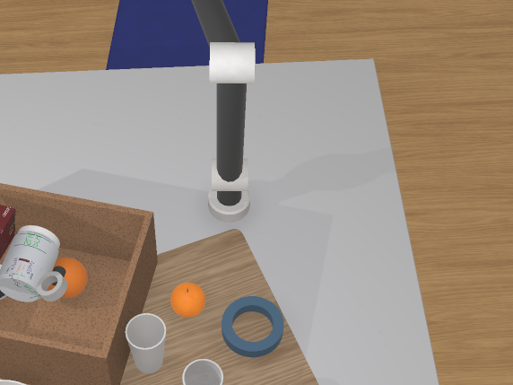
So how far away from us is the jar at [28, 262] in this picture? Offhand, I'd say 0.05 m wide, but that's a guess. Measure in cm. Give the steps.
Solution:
Physical size ~ 8.2 cm
Opposite edges: (6, 254), (48, 271)
Size in the image = sqrt((48 - 6)**2 + (271 - 254)**2) = 45 px
Focal length ~ 1040 px
Distance from the camera = focal length * physical size / size in the image = 1040 * 8.2 / 45 = 189.5 cm
